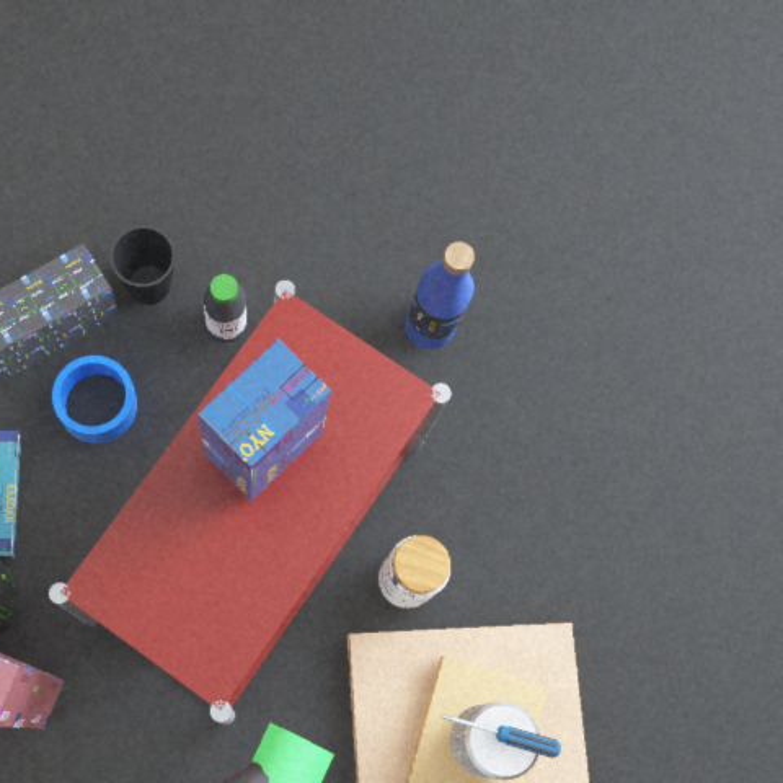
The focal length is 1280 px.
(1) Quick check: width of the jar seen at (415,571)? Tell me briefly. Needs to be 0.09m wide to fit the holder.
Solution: That'd be about 0.06m.
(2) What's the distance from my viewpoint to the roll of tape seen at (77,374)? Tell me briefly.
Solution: It's about 1.5m away.
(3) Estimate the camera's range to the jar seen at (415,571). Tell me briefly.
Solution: 1.33m, roughly.
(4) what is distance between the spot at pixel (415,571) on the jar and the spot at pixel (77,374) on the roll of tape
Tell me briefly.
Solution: Approximately 0.46m.
